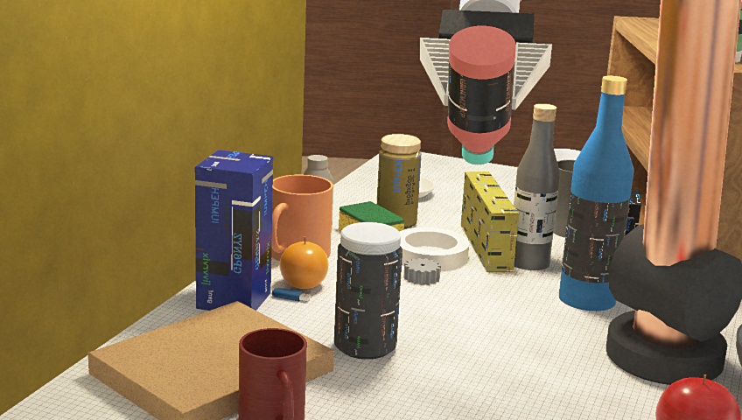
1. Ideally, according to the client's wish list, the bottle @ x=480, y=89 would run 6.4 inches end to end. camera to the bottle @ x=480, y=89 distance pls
37.4 inches
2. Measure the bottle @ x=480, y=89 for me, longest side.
5.4 inches
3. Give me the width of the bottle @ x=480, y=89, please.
2.2 inches
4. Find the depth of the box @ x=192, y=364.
46 inches
